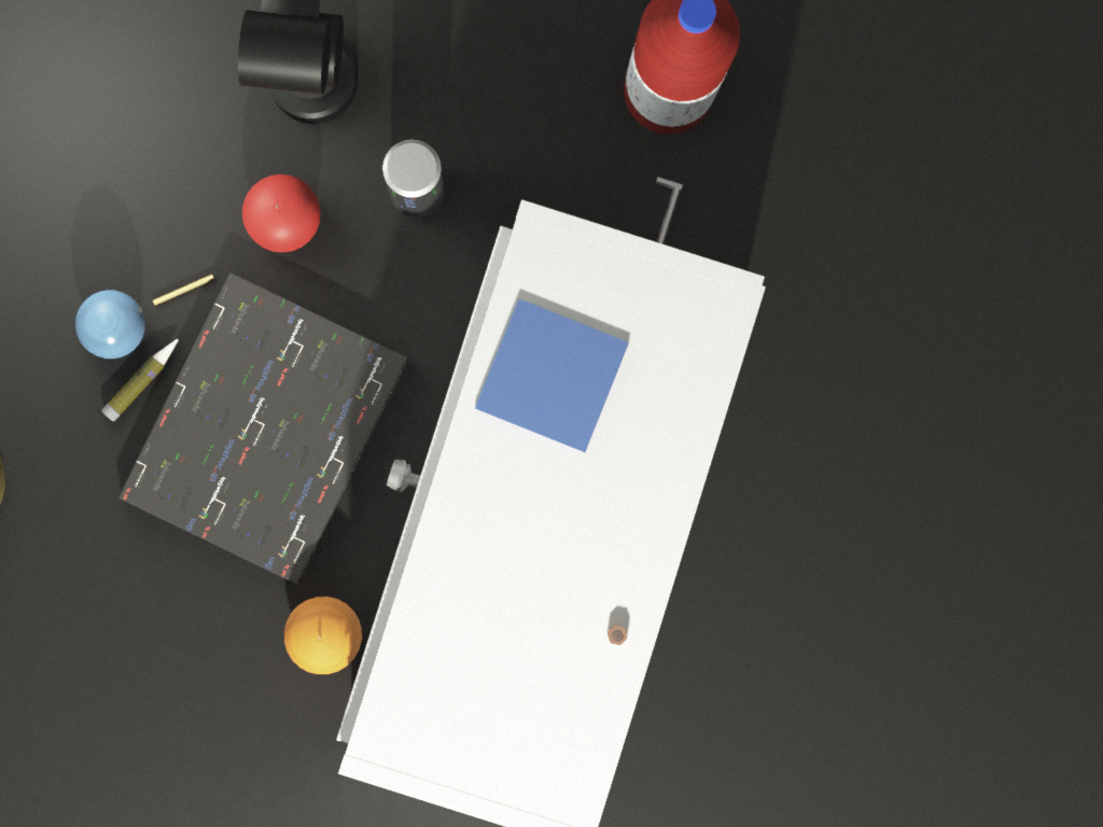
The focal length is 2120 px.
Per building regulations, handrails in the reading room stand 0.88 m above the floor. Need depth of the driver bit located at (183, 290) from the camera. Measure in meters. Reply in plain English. The distance from the camera to the driver bit located at (183, 290) is 2.1 m.
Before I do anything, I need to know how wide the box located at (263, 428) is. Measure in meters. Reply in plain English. The box located at (263, 428) has a width of 0.2 m.
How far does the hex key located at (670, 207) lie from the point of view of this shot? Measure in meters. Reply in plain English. In camera coordinates, the hex key located at (670, 207) has a depth of 2.1 m.
